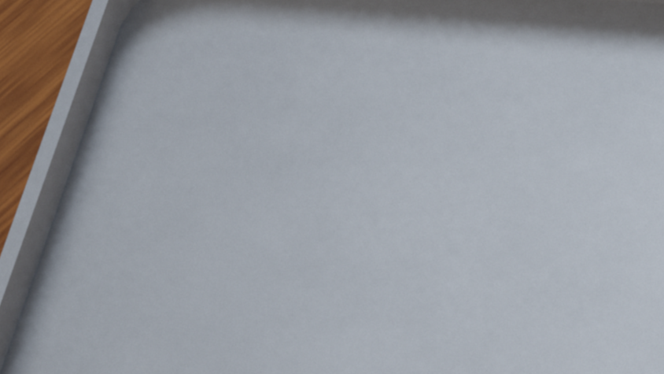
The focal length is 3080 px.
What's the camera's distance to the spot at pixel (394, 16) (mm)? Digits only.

1022

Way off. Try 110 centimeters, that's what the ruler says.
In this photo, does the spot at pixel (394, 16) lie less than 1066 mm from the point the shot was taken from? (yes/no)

no

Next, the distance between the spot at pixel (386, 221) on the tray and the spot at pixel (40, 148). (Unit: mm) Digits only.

119

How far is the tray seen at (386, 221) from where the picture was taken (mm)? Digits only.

1026

